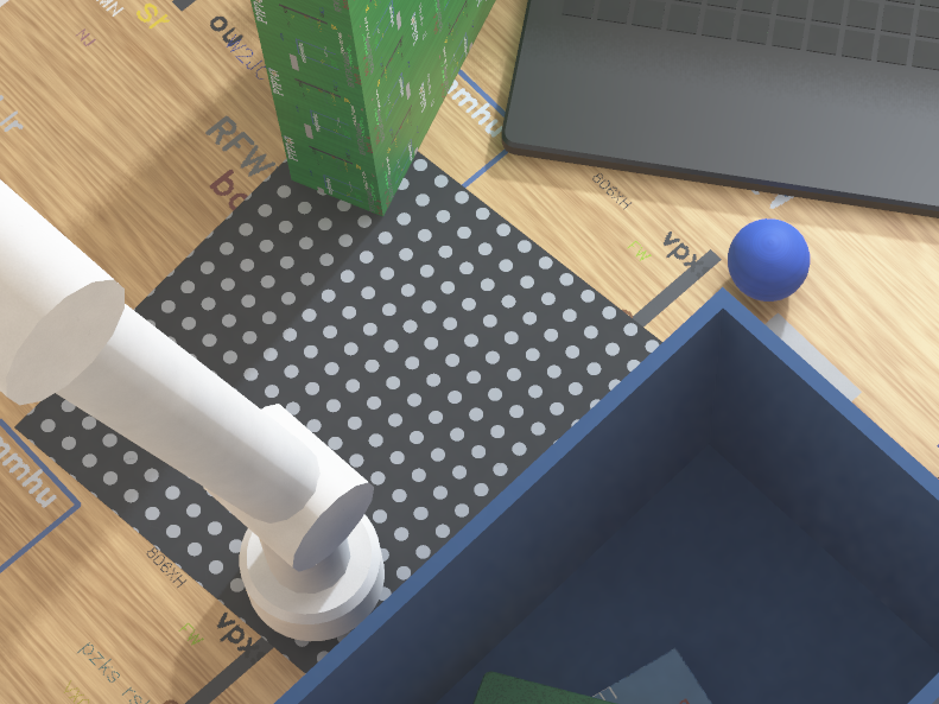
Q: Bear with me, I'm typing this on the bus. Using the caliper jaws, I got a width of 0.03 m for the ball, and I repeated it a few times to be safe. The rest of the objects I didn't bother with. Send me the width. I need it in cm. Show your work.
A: Real span = 3.0 cm (your figure)
So the width is 3.0 cm.
